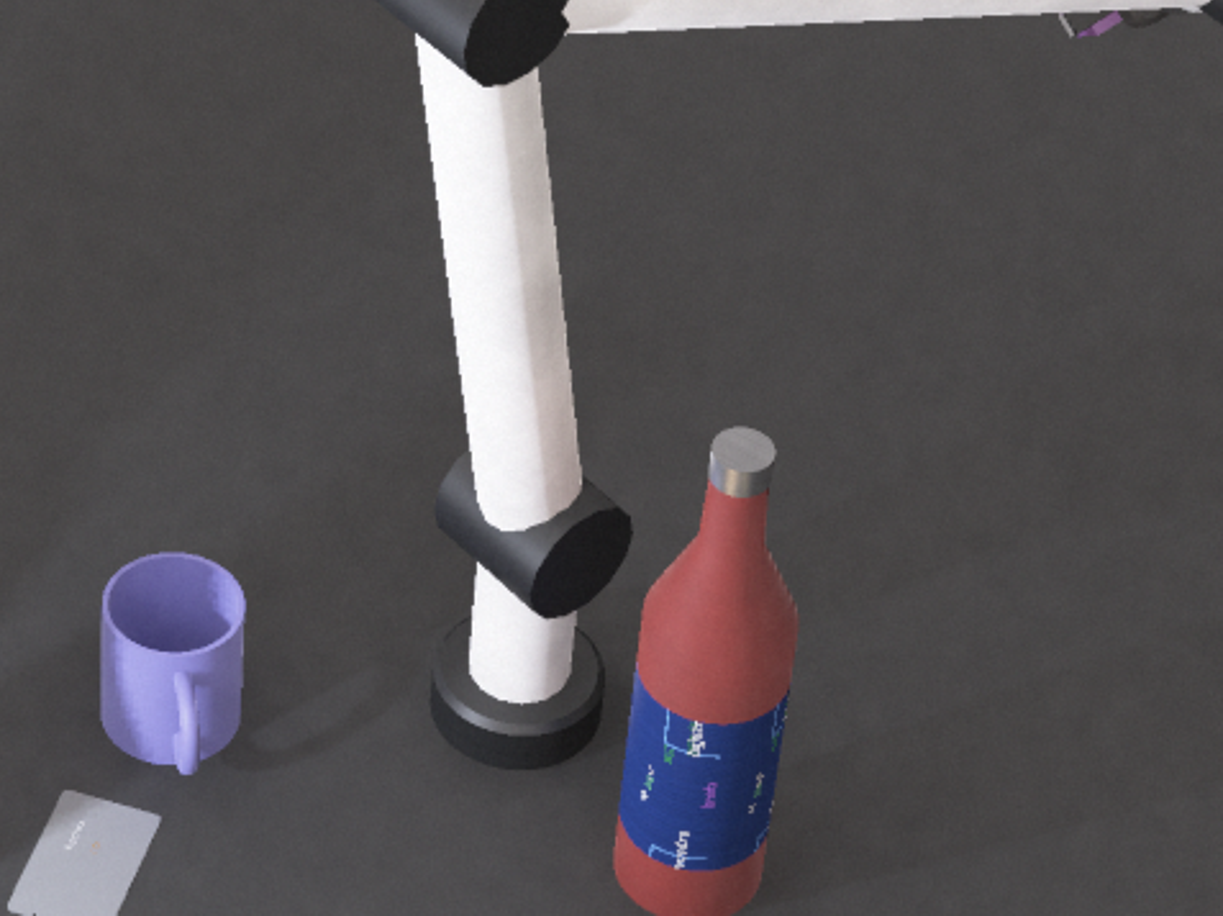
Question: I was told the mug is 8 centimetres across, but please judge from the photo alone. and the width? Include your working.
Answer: Depth ≈ 262.2 cm
Edge pixels: (101, 660), (242, 665)
Apparent size = √((242 - 101)² + (665 - 660)²) = 141 px
Focal length ≈ 5100 px
Actual size = depth · apparent size / focal length = 262.2 · 141 / 5100 = 7.2 cm
